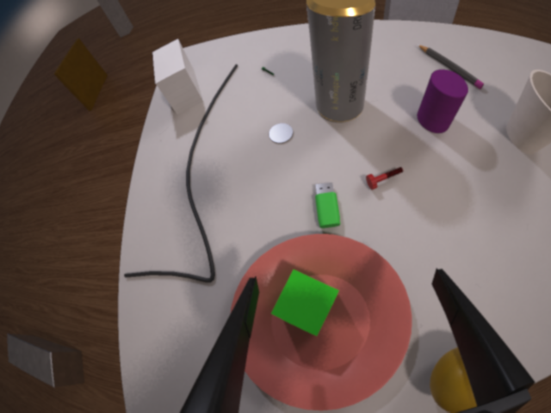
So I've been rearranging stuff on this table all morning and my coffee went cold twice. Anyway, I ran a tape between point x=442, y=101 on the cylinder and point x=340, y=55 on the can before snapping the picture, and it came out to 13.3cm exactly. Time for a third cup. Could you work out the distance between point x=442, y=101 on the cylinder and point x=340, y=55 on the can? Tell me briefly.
Going straight from point x=442, y=101 on the cylinder to point x=340, y=55 on the can covers 13.3cm.
